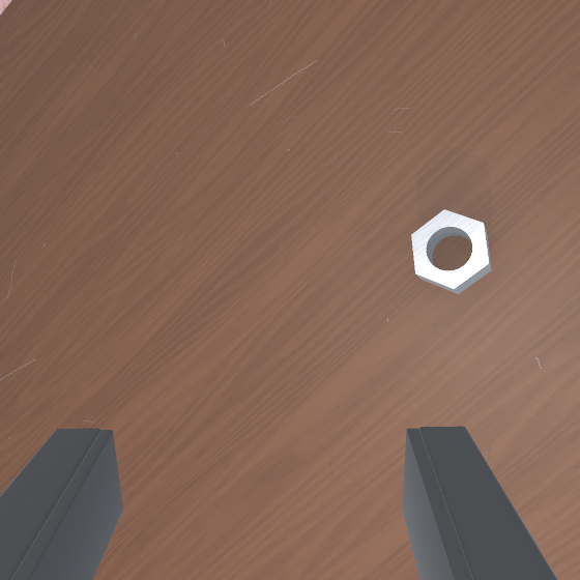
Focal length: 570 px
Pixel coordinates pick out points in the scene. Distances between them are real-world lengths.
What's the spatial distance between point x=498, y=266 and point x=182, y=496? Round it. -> The distance is about 24cm.
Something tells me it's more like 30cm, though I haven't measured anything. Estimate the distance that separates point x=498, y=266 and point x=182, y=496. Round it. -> Roughly 24cm in a straight line.
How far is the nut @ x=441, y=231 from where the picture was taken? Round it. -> That's 32cm.
